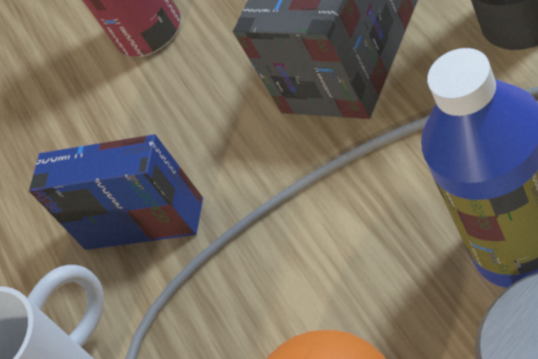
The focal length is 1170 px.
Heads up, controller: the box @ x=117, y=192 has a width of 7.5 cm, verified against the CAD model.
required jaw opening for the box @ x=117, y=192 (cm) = 7.5
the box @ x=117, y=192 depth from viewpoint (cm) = 57.3
